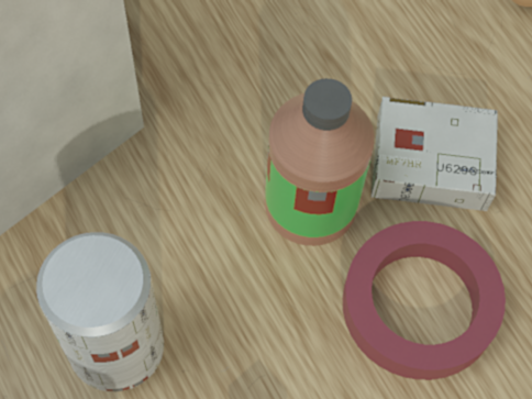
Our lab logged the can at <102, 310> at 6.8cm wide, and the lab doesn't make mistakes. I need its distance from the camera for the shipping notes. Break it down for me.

Actual size = 6.8 cm, as given
Opposite edges: (56, 335), (151, 287)
Size in pixels = √((151 - 56)² + (335 - 287)²) = 106 px
Focal length ≈ 950 px
Distance = focal length · actual size / size in pixels = 950 · 6.8 / 106 = 60.9 cm
